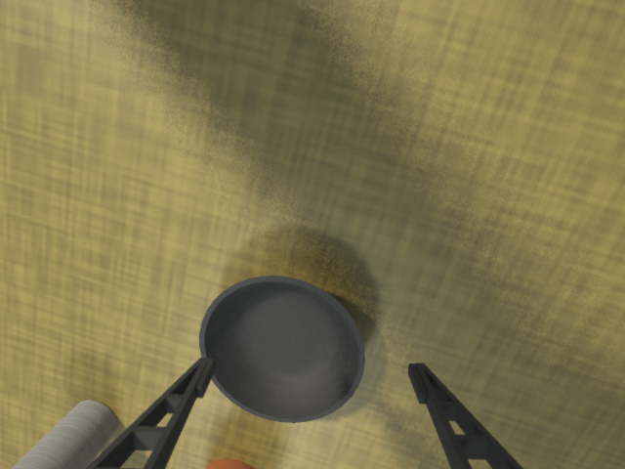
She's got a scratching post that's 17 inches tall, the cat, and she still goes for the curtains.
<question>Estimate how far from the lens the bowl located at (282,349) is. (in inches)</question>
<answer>9 inches</answer>
